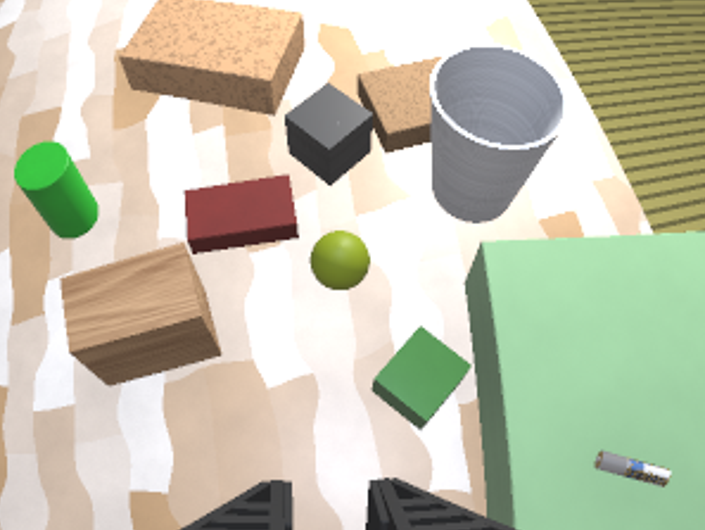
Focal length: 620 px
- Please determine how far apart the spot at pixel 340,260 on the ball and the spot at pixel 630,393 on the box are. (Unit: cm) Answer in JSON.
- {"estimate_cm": 20}
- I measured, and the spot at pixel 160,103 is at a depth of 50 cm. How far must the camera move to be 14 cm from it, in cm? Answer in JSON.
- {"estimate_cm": 36}
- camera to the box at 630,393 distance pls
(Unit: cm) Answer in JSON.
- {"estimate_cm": 33}
